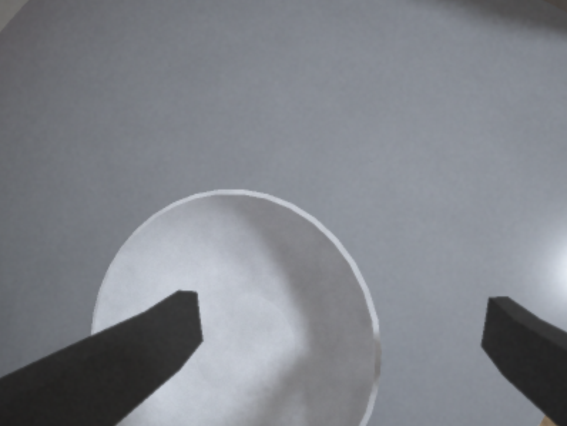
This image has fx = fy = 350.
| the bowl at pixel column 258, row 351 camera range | 22.6 cm |
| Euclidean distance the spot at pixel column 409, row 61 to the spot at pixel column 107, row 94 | 33.8 cm |
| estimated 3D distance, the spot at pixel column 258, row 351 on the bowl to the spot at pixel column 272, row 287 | 4.5 cm |
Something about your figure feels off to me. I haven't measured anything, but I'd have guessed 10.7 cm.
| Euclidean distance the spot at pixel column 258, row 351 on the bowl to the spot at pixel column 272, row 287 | 4.5 cm |
